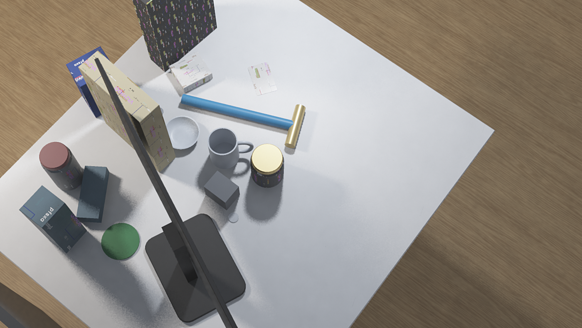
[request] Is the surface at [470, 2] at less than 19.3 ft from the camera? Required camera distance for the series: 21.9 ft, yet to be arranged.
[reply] Yes.
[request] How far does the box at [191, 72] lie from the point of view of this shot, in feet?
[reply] 6.2 ft.
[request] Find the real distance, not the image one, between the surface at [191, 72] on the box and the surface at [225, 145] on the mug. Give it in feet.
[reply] 0.7 ft.
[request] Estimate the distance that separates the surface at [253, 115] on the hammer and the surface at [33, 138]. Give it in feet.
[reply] 4.2 ft.
